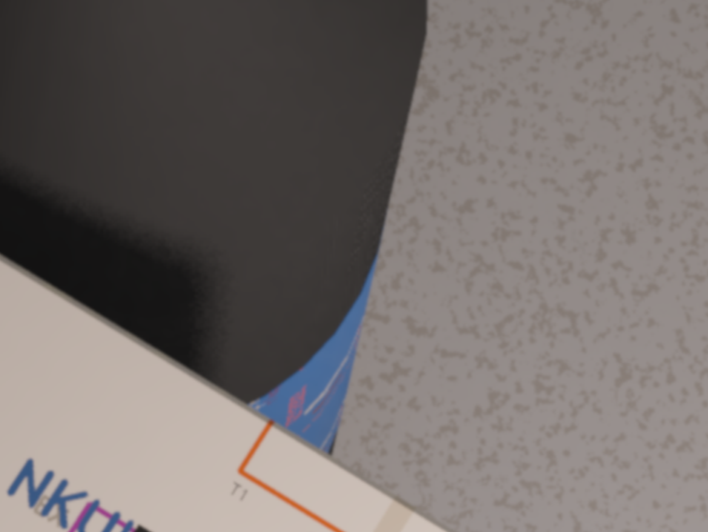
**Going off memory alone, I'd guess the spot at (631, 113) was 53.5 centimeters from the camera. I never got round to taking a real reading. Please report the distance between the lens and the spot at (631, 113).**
67.6 centimeters.

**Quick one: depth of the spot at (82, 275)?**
41.3 centimeters.

